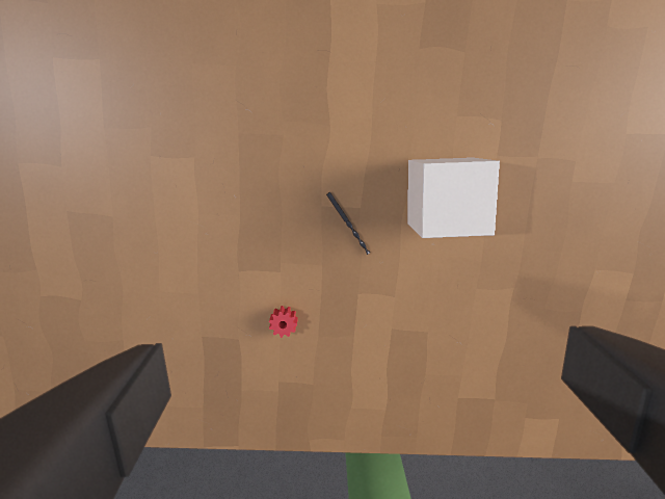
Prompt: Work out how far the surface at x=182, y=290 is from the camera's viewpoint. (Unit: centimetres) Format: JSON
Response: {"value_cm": 29.6}

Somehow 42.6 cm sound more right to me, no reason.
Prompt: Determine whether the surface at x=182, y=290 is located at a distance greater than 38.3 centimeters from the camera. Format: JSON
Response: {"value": false}

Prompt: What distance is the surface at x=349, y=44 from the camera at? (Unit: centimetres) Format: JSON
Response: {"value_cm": 25.7}

